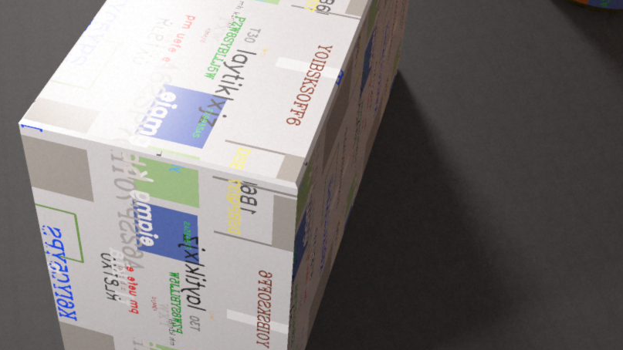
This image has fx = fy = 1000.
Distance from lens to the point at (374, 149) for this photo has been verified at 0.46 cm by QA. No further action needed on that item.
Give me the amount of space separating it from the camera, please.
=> About 34.3 cm, going by the photo. Is 0.46 cm a typo?
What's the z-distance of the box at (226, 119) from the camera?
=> approximately 21.7 cm
